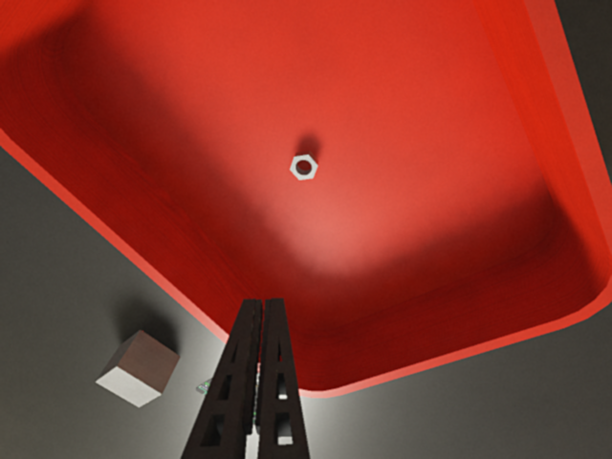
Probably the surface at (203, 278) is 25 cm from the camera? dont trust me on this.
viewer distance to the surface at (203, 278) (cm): 19.5
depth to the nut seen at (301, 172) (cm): 18.3
